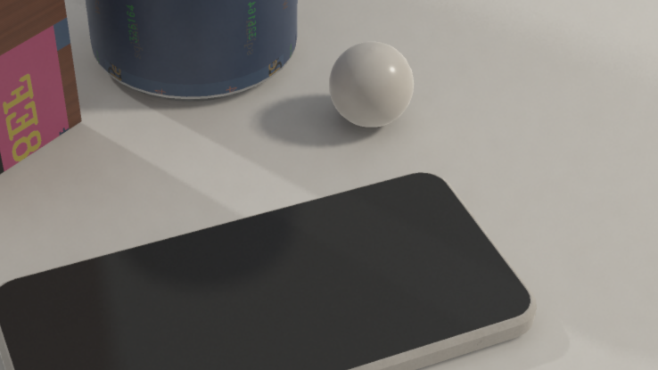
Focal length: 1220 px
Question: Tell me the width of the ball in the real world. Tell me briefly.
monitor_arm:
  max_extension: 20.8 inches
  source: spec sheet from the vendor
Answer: Looks like 1.1 inches.

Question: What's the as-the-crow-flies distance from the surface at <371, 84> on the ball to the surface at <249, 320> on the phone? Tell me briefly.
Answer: About 3.9 inches apart.

